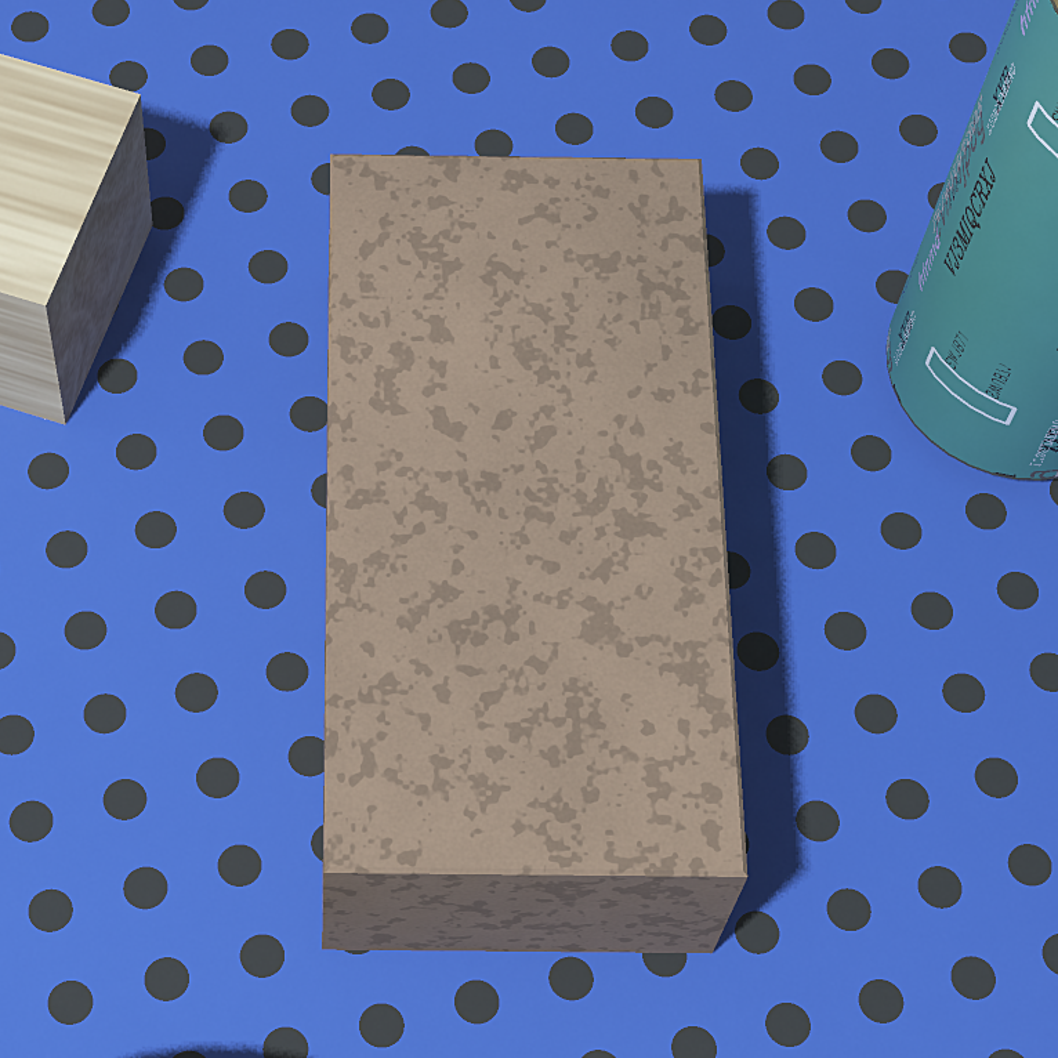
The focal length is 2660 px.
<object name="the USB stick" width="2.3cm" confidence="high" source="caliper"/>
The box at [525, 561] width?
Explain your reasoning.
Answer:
Distance ~ 47.0 cm
Endpoints: (327, 551), (726, 555)
Span in the image = sqrt((726 - 327)**2 + (555 - 551)**2) = 399 px
Real span = distance * span in the image / focal length = 47.0 * 399 / 2660 = 7.0 cm
